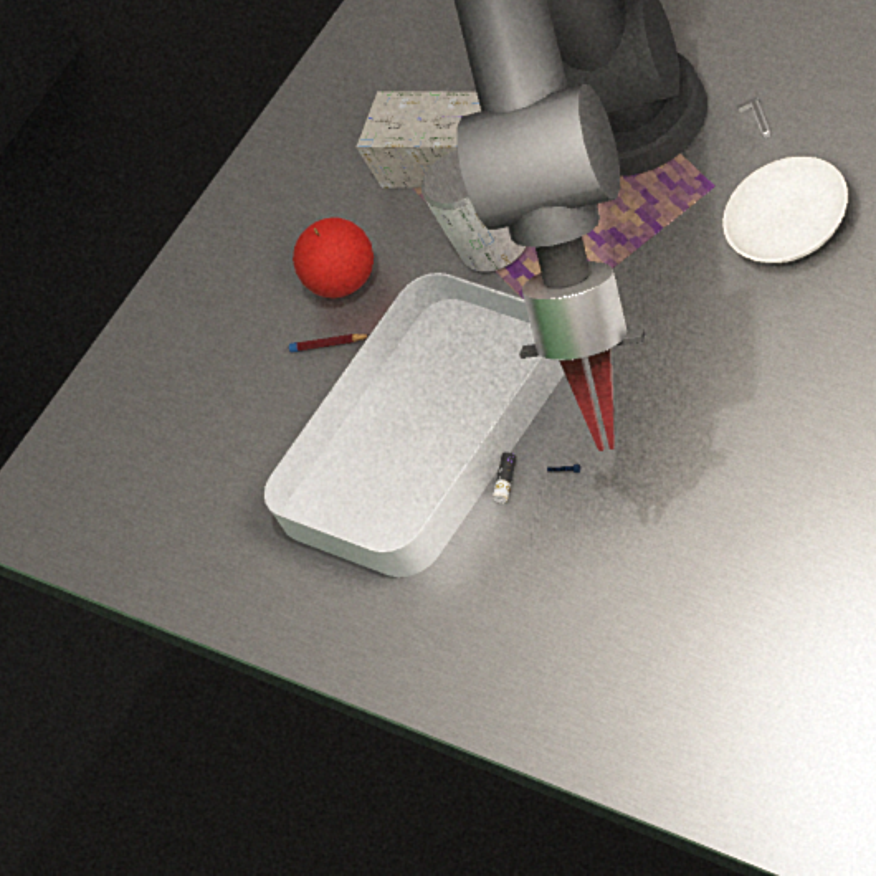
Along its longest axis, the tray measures 0.32 metres.
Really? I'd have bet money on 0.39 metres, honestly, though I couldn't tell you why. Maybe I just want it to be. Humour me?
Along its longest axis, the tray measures 0.32 metres.
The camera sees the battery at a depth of 5.34 metres.
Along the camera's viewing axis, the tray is 5.44 metres out.
